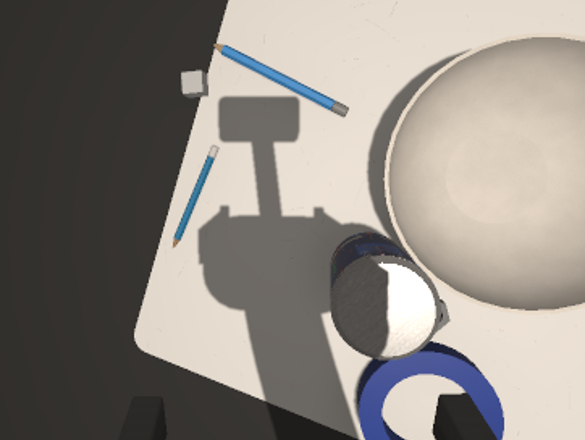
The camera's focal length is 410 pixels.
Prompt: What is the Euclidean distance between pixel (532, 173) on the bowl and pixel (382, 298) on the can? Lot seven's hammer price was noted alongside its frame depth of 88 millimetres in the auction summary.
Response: 192 millimetres.

